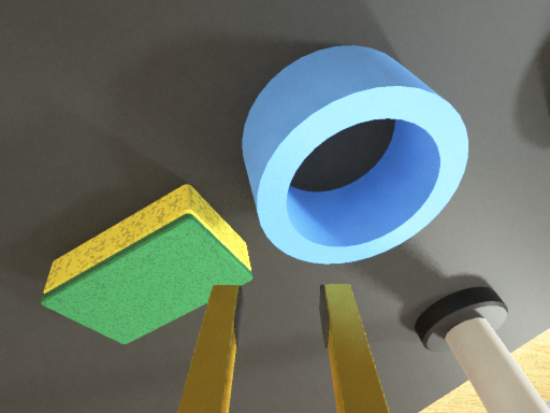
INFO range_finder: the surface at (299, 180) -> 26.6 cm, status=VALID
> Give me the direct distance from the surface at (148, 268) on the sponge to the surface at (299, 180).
approximately 11.9 cm
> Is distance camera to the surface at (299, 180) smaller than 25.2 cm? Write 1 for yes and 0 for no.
0
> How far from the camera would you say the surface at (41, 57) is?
approximately 18.1 cm
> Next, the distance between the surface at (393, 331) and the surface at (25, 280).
approximately 39.2 cm
